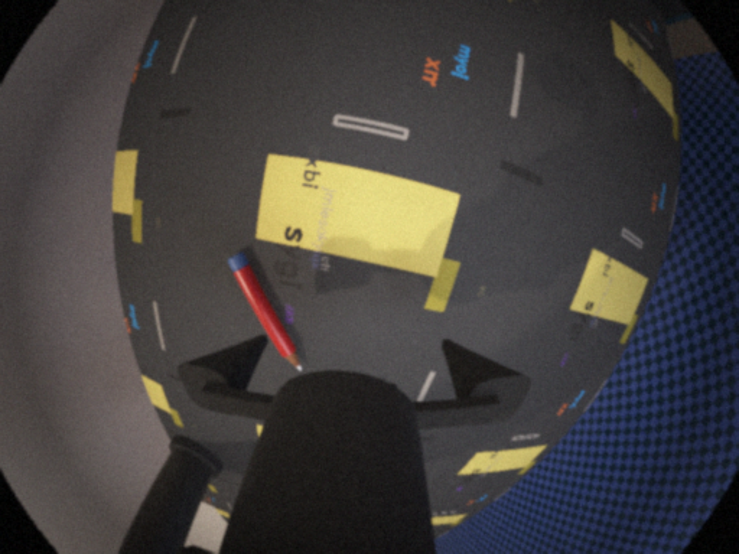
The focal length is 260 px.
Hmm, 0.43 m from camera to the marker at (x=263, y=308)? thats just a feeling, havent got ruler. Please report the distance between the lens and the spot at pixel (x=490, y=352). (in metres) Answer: 0.189 m
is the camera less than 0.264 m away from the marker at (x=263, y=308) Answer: yes
